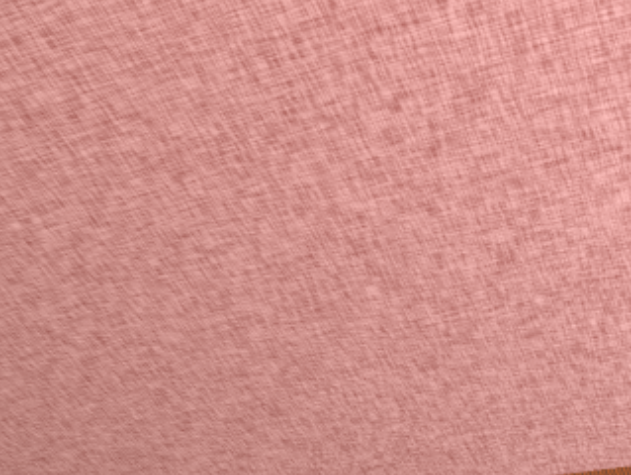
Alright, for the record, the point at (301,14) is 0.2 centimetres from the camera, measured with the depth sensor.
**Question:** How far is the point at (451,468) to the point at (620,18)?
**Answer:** 42.8 centimetres

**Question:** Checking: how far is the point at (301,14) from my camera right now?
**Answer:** 0.2 centimetres can't be right. It looks like about 49.3 centimetres.

